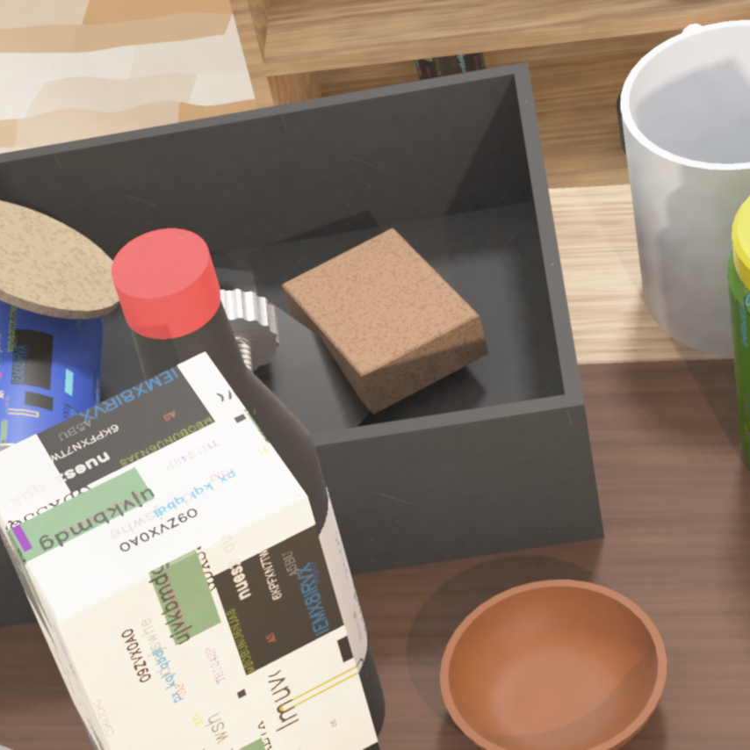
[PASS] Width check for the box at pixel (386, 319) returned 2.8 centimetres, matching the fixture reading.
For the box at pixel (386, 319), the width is 2.8 centimetres.
